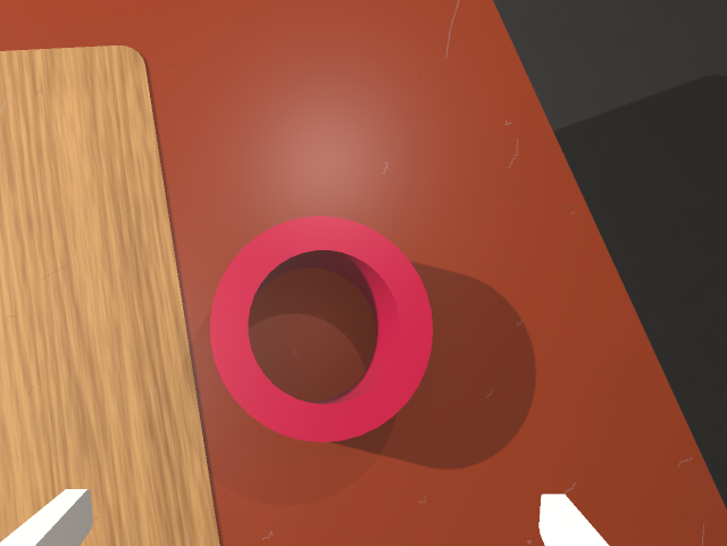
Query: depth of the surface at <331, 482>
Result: 32.6 centimeters.
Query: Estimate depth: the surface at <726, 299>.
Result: 118.2 centimeters.
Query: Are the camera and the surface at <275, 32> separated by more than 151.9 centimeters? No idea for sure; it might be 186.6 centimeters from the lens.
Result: No.
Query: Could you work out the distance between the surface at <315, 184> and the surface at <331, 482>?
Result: 17.1 centimeters.
